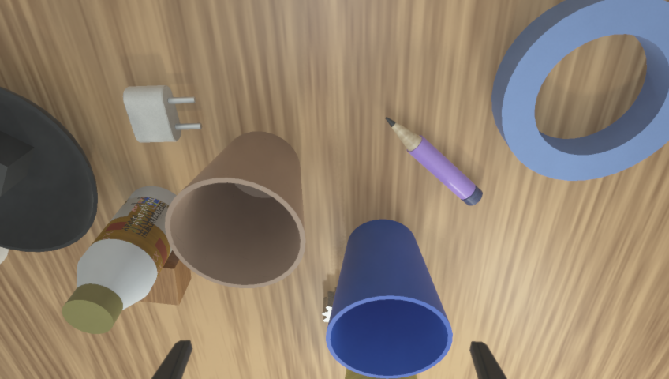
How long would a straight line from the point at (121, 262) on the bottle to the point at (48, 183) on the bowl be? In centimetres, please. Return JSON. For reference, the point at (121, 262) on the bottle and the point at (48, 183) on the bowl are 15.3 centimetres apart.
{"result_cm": 15.3}
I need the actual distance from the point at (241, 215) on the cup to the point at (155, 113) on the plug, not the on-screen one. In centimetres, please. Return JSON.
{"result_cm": 11.6}
